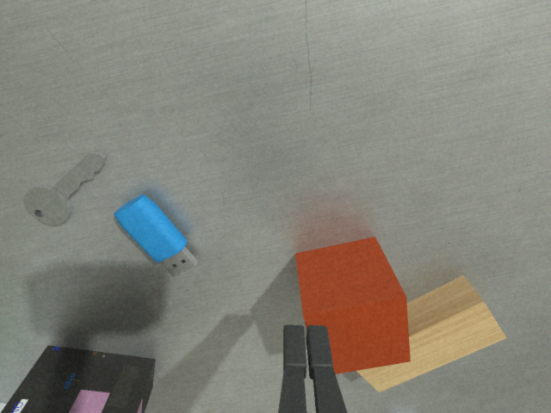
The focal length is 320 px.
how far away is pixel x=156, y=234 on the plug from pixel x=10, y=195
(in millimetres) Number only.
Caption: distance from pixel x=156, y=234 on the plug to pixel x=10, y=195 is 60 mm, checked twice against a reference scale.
60
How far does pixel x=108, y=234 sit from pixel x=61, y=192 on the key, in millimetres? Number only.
25
